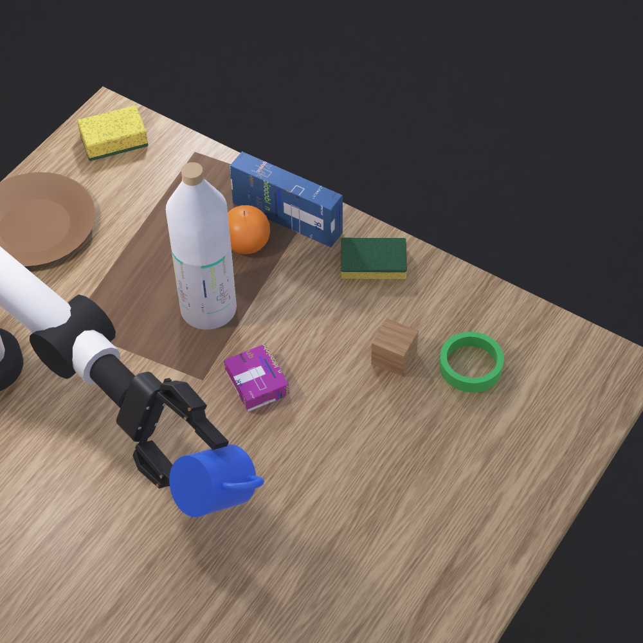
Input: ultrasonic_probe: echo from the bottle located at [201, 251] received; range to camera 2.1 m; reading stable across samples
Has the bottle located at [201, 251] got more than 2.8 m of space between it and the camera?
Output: no
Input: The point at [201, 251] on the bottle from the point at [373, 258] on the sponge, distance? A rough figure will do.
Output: Straight line: 0.3 m.
